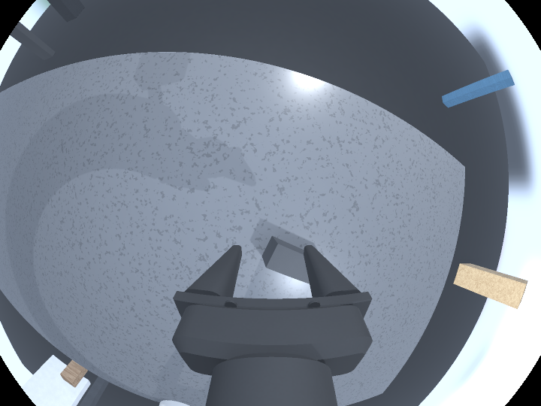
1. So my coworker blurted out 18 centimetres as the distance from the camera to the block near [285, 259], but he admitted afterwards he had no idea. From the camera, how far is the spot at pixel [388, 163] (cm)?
24.1
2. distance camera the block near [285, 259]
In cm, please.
18.4
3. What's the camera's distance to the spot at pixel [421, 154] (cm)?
25.4
